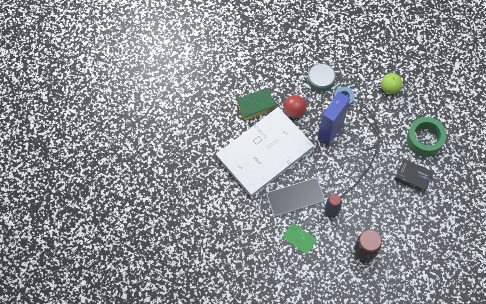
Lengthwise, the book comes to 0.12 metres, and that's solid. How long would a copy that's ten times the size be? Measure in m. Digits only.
1.2

